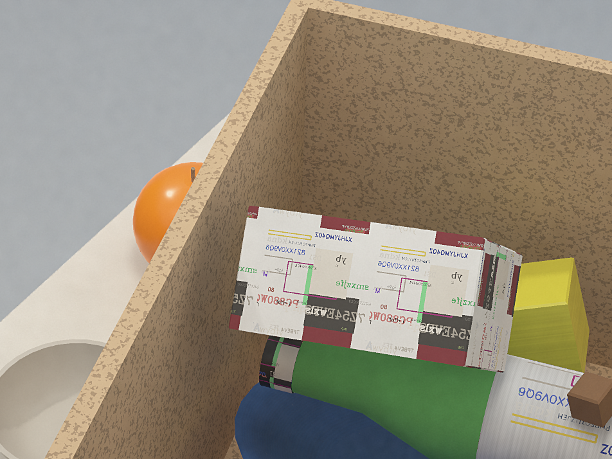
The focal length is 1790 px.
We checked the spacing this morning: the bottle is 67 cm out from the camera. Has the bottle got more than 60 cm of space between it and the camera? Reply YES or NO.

YES

